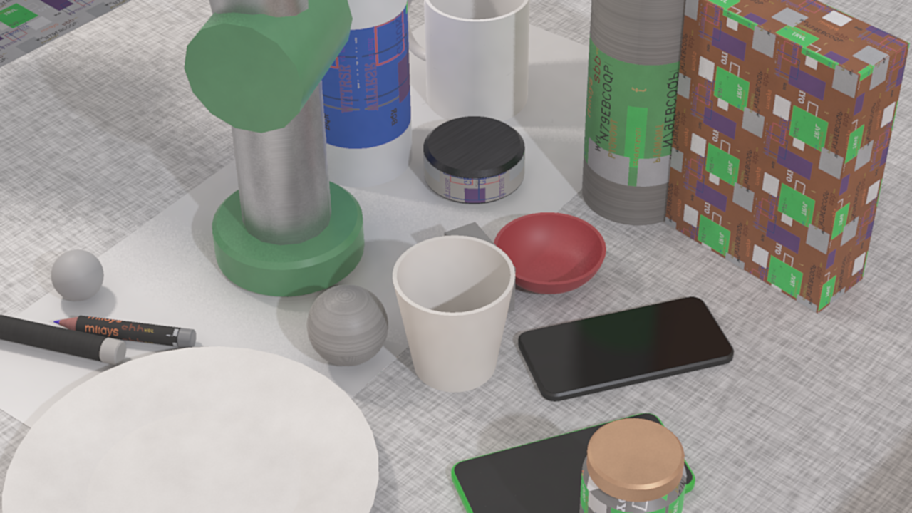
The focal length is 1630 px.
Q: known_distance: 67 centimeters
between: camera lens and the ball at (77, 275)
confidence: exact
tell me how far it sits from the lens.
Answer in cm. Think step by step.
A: Depth = 67.0 cm (your figure)
No estimate is needed, so the answer is 67.0 cm.
